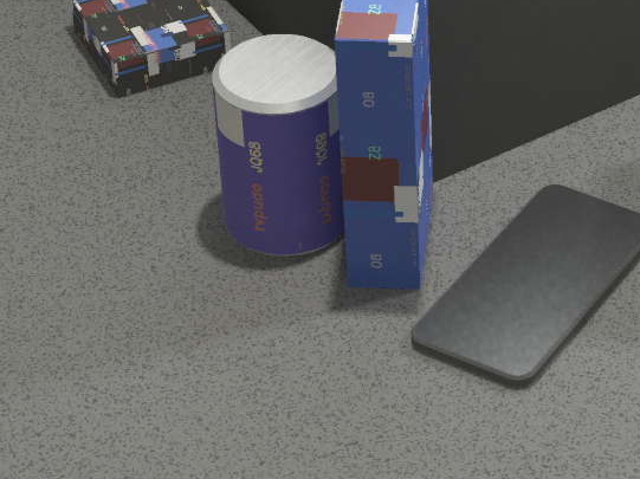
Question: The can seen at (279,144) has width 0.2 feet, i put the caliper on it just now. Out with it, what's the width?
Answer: 0.2 feet

